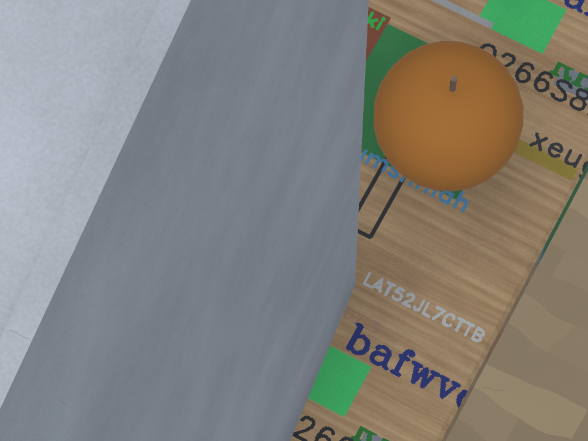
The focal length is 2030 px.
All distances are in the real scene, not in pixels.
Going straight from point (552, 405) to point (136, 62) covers 1.157 metres.
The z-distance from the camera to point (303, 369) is 0.771 metres.
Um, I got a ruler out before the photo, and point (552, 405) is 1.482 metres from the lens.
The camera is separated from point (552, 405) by 1.482 metres.
